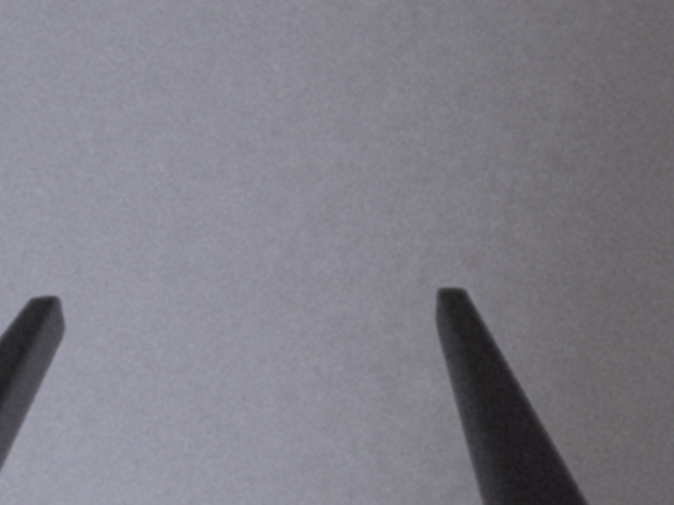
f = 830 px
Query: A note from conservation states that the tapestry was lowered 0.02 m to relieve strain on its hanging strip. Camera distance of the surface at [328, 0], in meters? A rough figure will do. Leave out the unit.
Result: 0.38
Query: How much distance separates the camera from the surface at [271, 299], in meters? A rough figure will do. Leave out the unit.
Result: 0.45
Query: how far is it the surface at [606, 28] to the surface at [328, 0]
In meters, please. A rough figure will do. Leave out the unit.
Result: 0.13
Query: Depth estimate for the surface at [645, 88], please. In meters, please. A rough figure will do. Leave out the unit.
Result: 0.4
